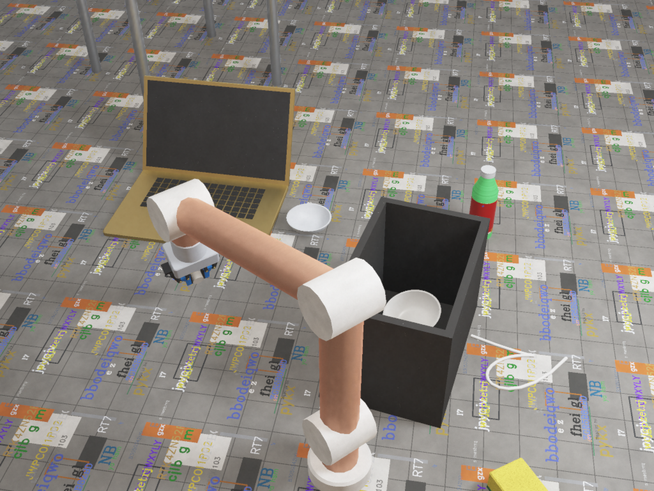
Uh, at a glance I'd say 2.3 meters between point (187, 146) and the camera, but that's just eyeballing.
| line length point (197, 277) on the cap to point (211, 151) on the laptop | 0.5 meters. |
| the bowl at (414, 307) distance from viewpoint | 1.4 meters. |
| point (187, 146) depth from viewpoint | 1.8 meters. |
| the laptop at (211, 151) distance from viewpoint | 1.8 meters. |
